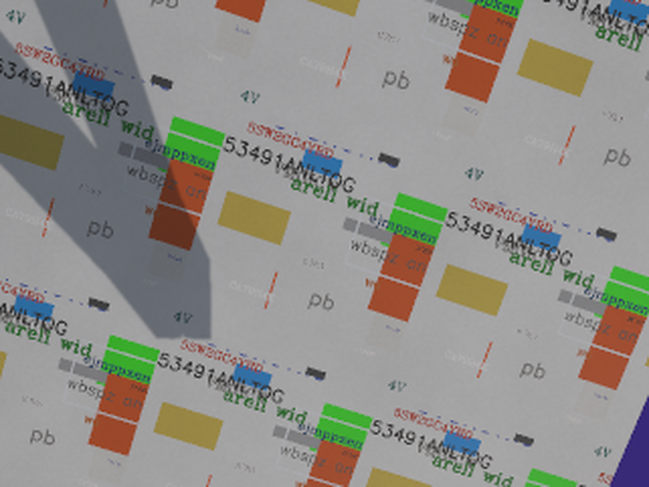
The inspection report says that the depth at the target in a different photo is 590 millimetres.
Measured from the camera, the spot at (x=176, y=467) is 201 millimetres away.
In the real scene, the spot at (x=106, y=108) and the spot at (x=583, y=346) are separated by 118 millimetres, point to point.
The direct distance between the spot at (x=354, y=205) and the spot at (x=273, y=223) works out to 18 millimetres.
